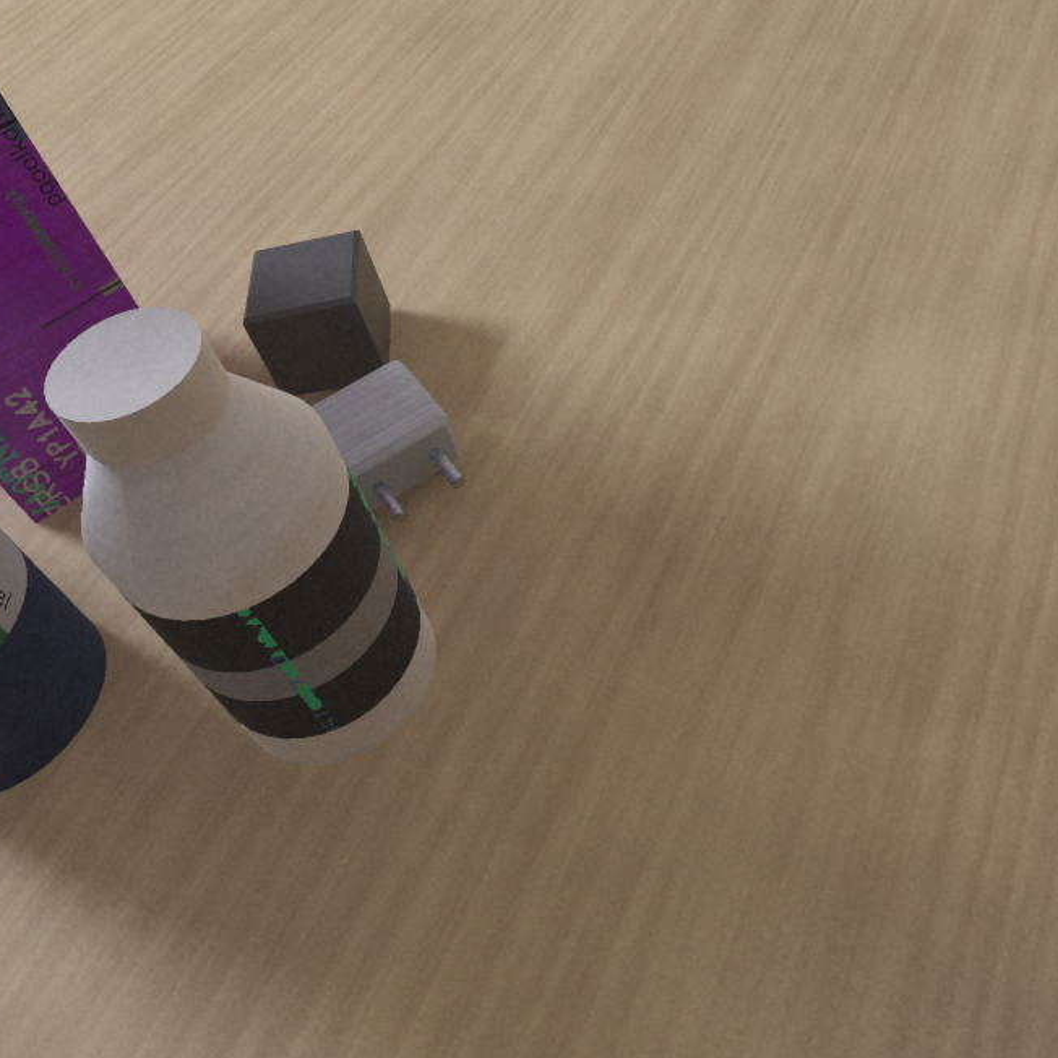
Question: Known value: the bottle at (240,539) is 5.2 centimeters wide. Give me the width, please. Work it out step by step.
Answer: True span = 5.2 cm (your figure)
Answer: 5.2 cm
